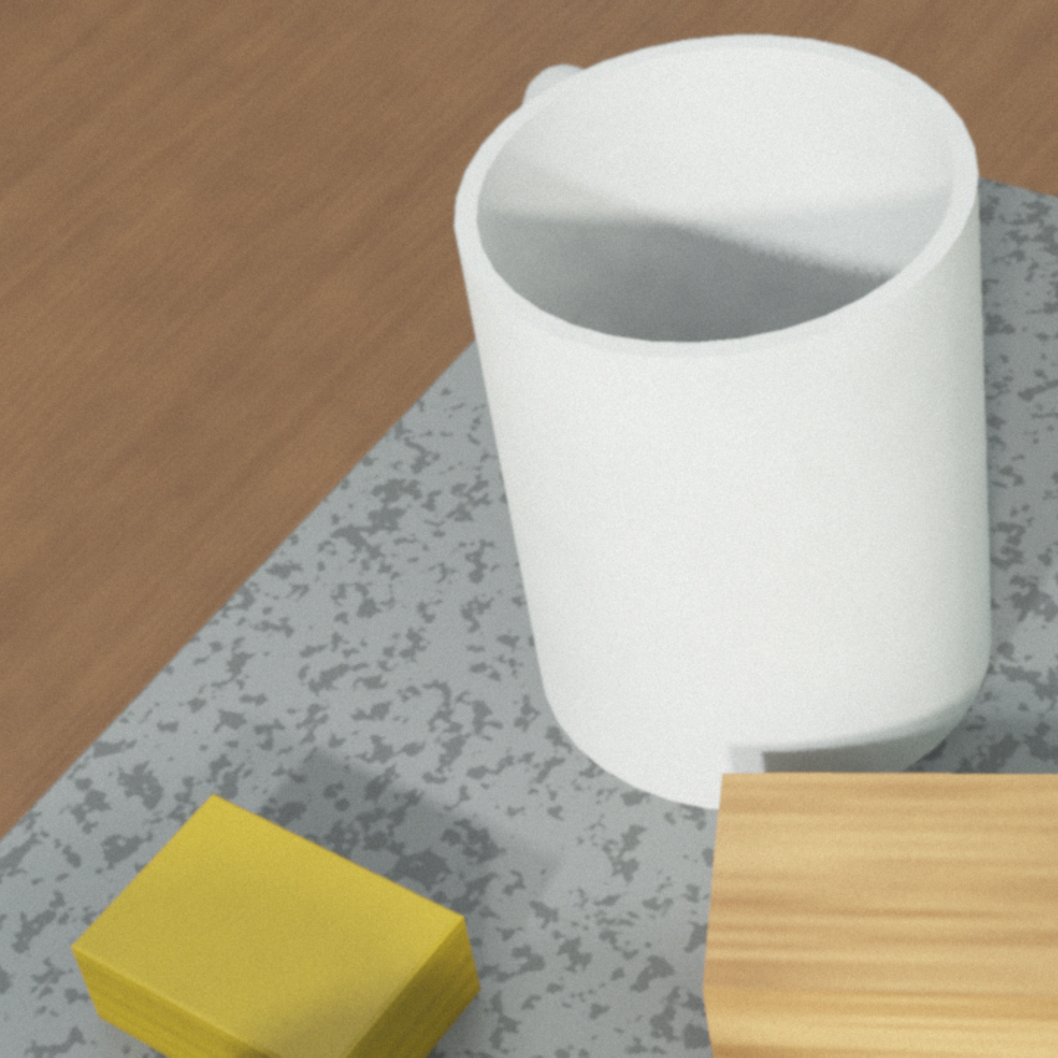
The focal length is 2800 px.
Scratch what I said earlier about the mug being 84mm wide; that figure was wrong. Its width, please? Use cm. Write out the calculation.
Distance ≈ 40.3 cm
Edges: (501, 462), (982, 371)
Apparent size = √((982 − 501)² + (462 − 371)²) = 490 px
Actual size = distance × apparent size / focal length = 40.3 × 490 / 2800 = 7.1 cm
